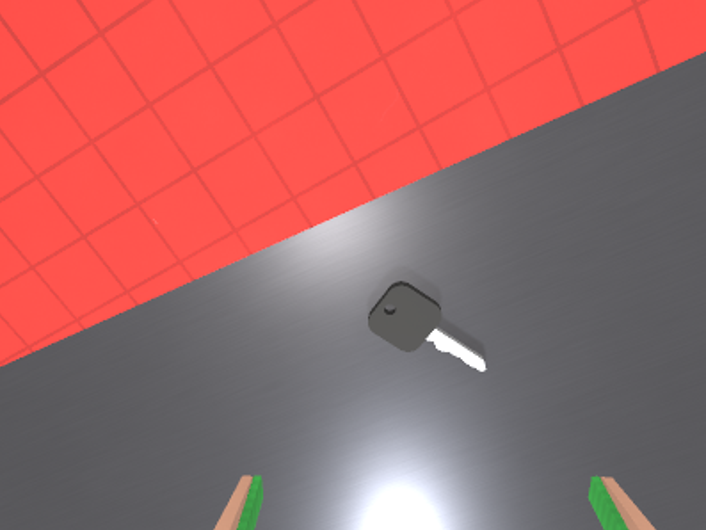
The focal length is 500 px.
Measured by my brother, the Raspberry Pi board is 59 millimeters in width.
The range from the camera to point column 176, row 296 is 178 millimeters.
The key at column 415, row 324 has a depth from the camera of 172 millimeters.
